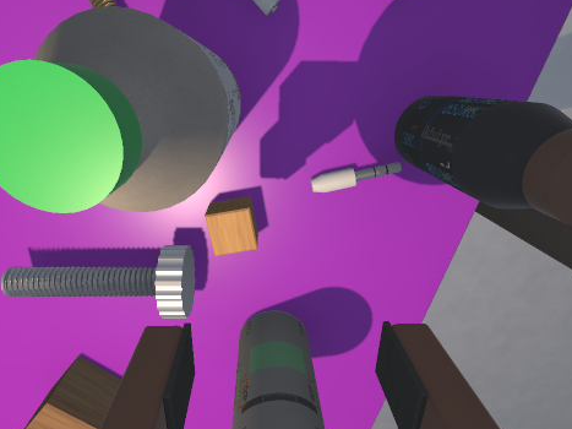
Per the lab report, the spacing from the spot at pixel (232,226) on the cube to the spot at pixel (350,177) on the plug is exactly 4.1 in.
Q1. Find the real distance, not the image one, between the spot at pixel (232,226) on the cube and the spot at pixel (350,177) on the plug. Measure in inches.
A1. 4.1 in.

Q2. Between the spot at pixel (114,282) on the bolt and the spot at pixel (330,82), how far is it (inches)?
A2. 9.3 in.

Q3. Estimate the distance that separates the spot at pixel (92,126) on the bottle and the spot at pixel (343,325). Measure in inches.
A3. 12.9 in.

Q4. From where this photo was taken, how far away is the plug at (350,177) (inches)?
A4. 12 in.

